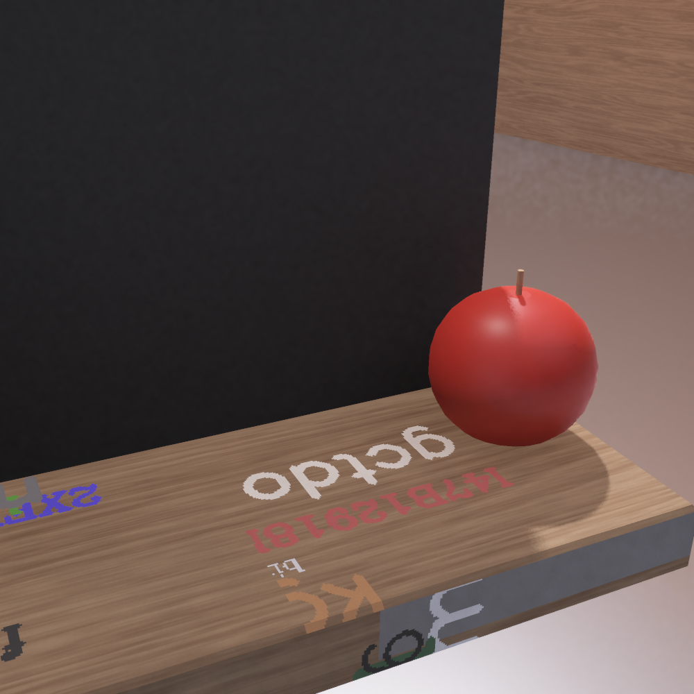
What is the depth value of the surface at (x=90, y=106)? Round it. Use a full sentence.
Along the camera's viewing axis, the surface at (x=90, y=106) is 13 inches out.

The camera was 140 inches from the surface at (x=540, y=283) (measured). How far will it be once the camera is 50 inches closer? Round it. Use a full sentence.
That would be 90 inches.

